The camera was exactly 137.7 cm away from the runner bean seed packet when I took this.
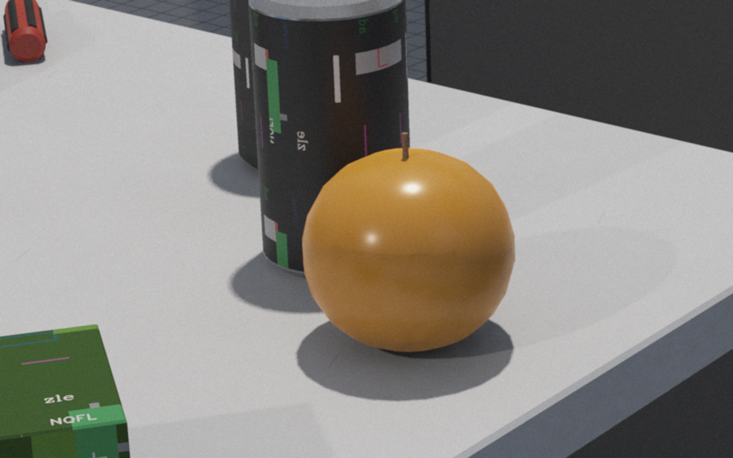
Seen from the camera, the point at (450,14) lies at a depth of 244.4 cm.
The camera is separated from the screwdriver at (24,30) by 123.6 cm.
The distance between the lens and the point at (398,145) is 93.4 cm.
